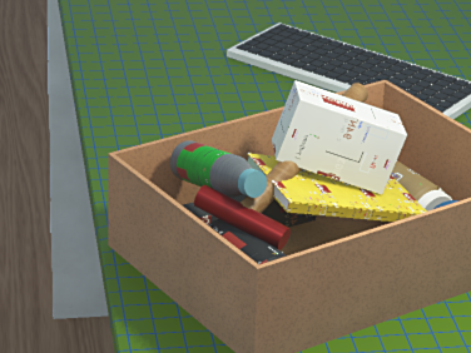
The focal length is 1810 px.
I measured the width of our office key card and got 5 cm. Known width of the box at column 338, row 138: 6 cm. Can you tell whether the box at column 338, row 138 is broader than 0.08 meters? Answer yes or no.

no

